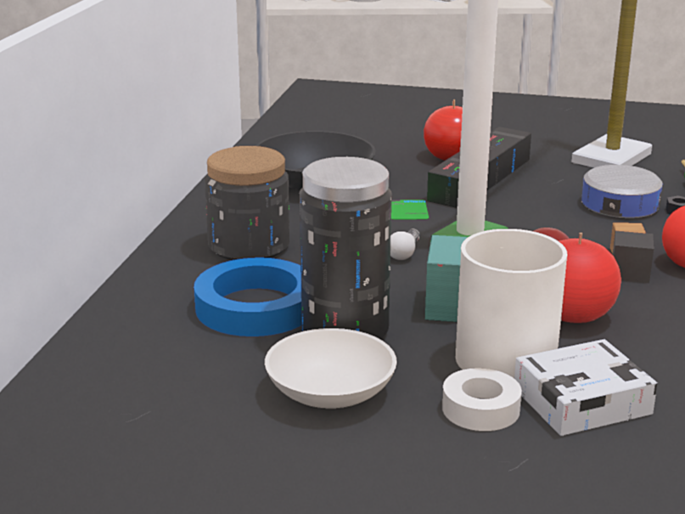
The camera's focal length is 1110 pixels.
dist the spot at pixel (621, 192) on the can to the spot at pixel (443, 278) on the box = 31.3 cm
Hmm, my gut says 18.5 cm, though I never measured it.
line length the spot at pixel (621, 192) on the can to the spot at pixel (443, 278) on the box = 31.3 cm
